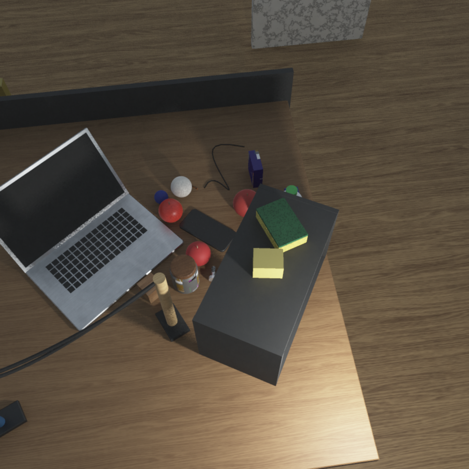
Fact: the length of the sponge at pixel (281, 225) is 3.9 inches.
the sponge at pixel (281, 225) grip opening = 2.6 inches
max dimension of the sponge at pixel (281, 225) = 3.9 inches
